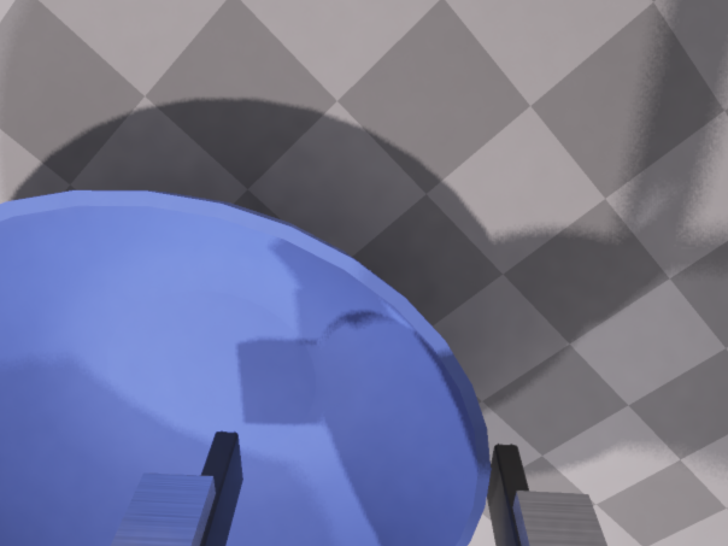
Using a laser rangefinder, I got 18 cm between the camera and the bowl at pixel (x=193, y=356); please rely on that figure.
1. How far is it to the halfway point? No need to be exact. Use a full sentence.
That would be 9 cm.
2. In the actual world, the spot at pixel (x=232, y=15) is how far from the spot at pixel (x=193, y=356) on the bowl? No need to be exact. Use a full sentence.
The vector from the spot at pixel (x=193, y=356) on the bowl to the spot at pixel (x=232, y=15) has a length of 10 cm.
